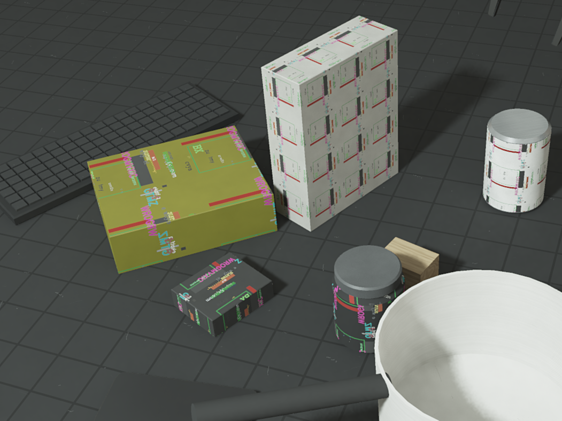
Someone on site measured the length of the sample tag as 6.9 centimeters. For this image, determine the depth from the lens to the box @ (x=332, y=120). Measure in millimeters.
1082 millimeters

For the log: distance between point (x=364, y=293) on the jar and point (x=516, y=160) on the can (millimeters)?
292 millimeters

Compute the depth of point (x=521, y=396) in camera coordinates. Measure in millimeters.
910 millimeters

